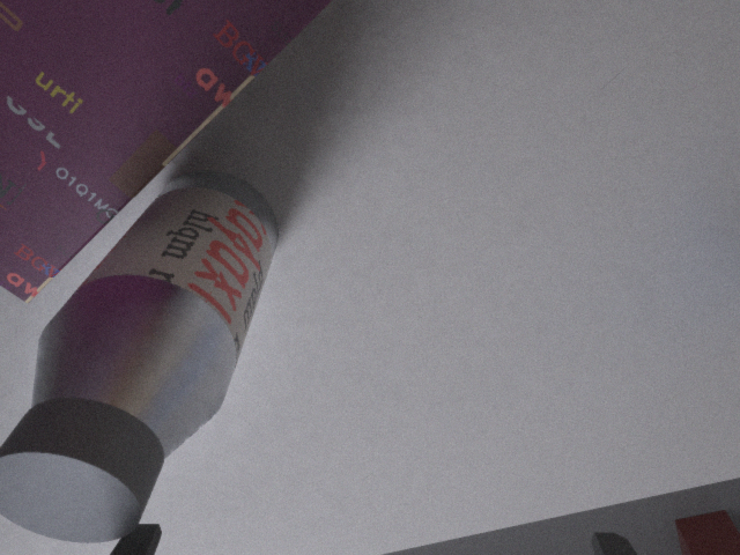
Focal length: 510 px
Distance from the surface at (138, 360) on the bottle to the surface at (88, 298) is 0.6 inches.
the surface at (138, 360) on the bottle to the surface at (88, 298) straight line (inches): 0.6
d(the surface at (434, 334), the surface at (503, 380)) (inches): 1.2
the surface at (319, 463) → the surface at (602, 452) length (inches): 4.2
